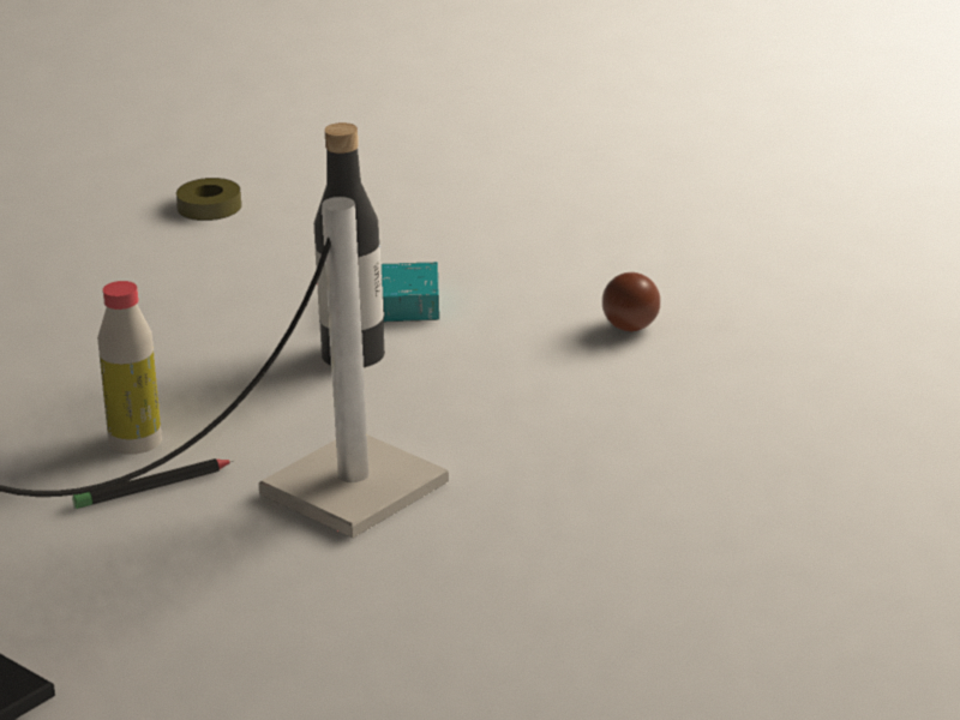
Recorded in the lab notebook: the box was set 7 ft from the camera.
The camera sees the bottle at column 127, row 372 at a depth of 6 ft.
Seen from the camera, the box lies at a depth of 7 ft.
